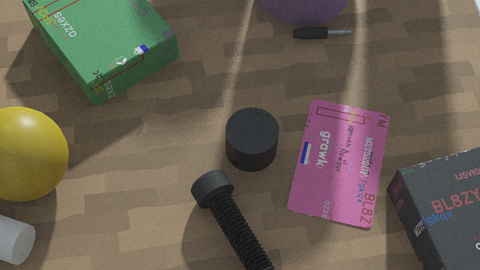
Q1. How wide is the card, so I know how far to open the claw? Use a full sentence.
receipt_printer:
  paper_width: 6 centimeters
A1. Measured across, the card comes to 5.4 centimeters.

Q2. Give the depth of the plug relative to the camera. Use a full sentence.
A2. The distance from the camera to the plug is 41.7 centimeters.

